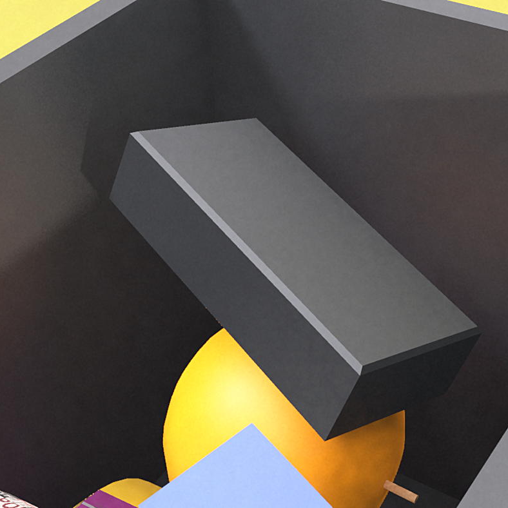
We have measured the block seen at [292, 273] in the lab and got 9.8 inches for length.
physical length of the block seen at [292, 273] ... 9.8 inches.
